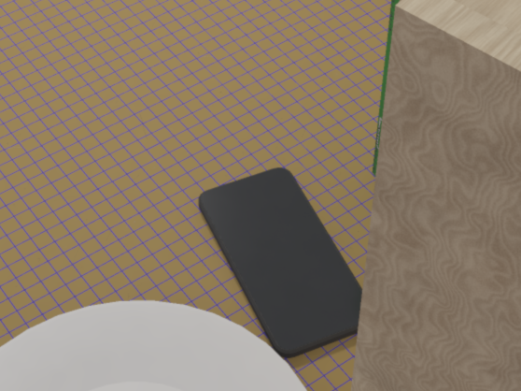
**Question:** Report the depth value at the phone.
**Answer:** Roughly 77.6 centimeters

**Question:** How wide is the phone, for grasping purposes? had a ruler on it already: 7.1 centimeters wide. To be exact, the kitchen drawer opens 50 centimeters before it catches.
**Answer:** 7.1 centimeters

